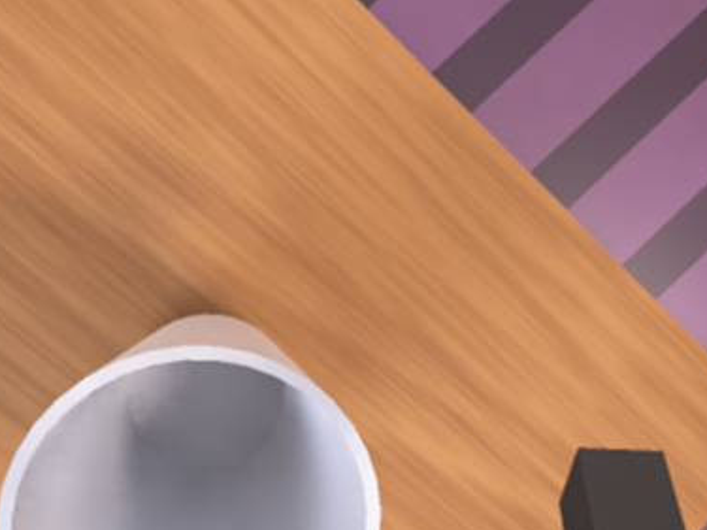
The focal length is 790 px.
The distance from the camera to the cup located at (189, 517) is 25.2 cm.
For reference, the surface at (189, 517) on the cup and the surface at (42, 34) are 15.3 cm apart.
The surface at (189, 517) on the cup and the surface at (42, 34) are 15.3 cm apart.
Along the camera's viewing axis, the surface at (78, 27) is 24.7 cm out.
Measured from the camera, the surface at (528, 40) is 27.1 cm away.
